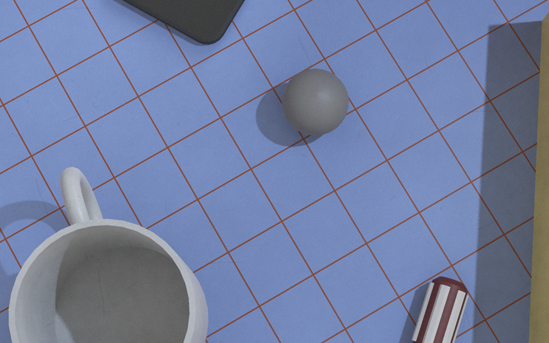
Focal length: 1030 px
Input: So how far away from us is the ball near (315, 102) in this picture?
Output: 56.1 centimetres
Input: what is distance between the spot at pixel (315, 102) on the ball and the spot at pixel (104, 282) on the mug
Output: 15.5 centimetres
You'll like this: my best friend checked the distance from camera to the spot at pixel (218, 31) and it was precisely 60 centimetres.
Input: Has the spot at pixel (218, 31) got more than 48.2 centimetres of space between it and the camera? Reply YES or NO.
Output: YES
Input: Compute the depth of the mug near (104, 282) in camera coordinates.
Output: 57.7 centimetres
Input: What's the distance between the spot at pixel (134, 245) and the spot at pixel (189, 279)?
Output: 9.3 centimetres
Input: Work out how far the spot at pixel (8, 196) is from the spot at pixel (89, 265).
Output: 6.3 centimetres
